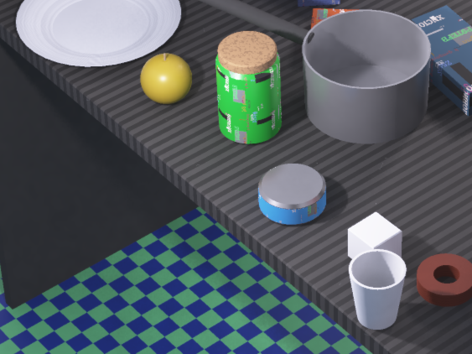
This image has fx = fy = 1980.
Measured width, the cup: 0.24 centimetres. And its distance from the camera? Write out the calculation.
0.24 centimetres can't be right, so I'll go by the picture.
Real size ~ 5.7 cm
Edges: (352, 289), (401, 289)
Size in pixels = 401 - 352 = 49 px
Depth = focal length * real size / size in pixels = 1980 * 5.7 / 49 = 230.3 cm
